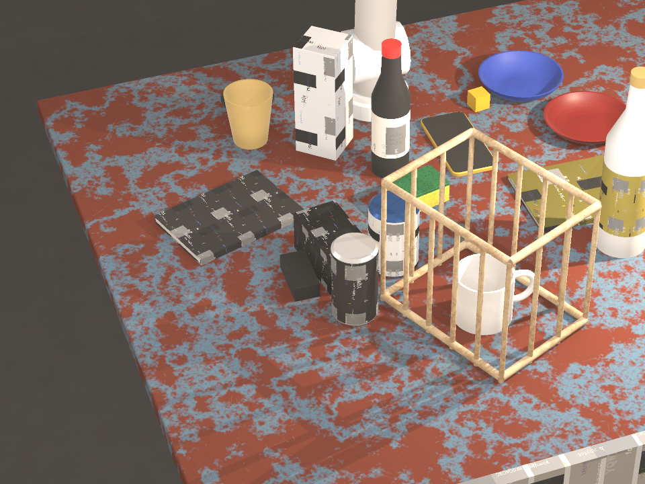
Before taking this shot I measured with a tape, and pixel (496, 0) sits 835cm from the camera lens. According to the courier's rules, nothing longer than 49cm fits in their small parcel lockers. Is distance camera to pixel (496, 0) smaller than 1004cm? yes
